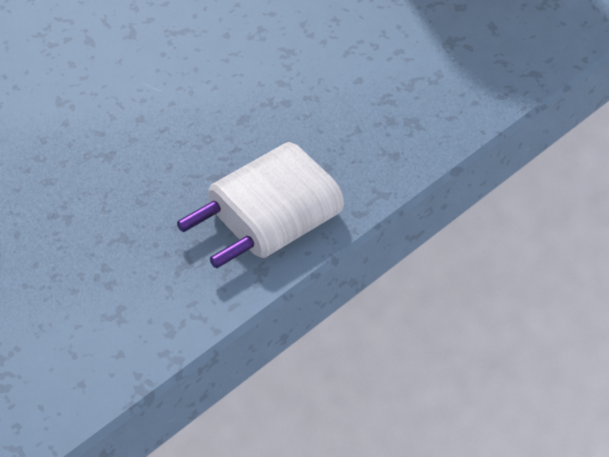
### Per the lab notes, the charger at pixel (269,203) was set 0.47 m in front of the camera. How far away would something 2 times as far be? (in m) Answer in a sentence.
Going by the figure you gave, it's 0.94 m.

